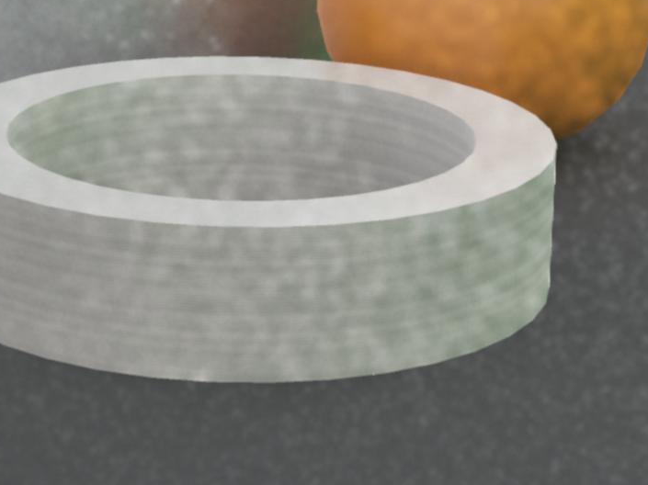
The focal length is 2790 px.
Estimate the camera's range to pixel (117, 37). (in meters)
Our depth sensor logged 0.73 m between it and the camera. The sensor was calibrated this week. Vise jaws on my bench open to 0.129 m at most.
0.73
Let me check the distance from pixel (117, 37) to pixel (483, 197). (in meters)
0.188
